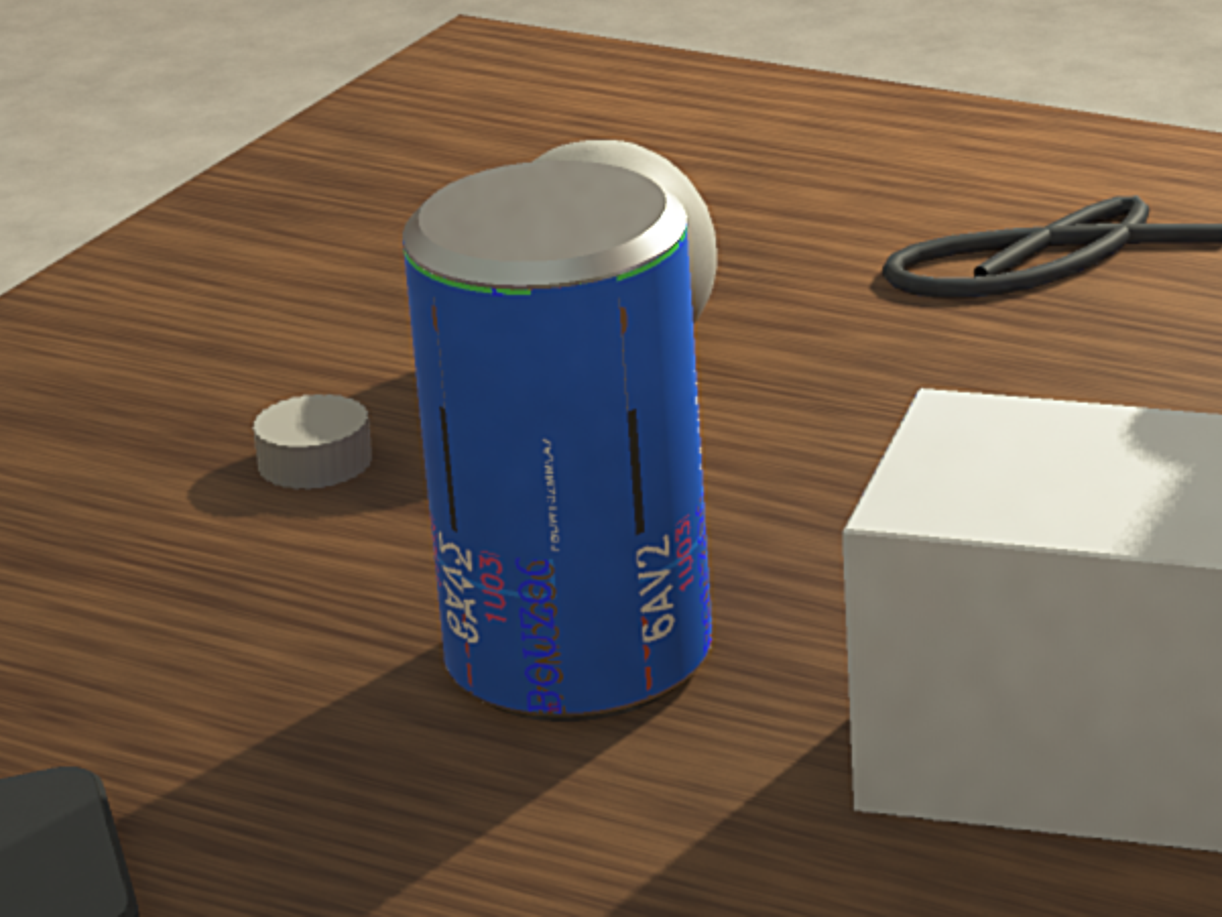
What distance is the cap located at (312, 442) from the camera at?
~94.5 cm.
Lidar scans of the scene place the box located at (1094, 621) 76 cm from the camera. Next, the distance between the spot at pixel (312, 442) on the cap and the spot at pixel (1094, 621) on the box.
~27.4 cm.
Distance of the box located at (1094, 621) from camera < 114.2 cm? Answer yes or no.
Yes.
